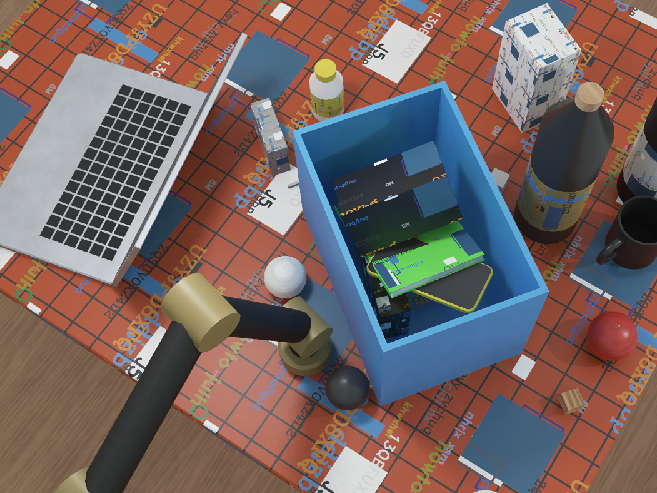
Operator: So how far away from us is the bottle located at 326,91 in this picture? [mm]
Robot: Around 1408 millimetres.
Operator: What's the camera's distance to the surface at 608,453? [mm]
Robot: Around 2004 millimetres.
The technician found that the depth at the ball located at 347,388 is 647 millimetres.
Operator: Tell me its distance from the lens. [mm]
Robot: 647 millimetres.
